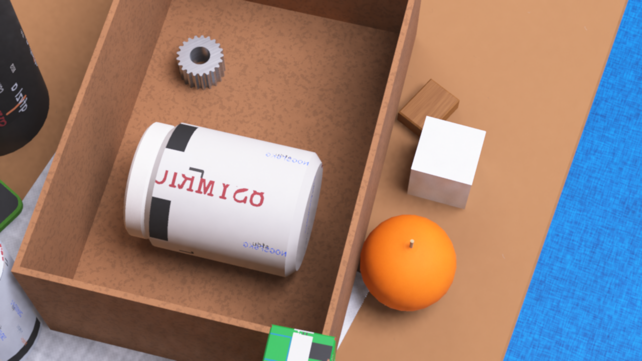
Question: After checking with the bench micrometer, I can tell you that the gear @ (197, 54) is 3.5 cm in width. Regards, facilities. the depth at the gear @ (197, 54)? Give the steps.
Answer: Actual size = 3.5 cm, as given
Opposite edges: (178, 66), (223, 59)
Size in the image = √((223 − 178)² + (66 − 59)²) = 46 px
Focal length ≈ 1210 px
Distance = focal length × actual size / size in the image = 1210 × 3.5 / 46 = 92.1 cm
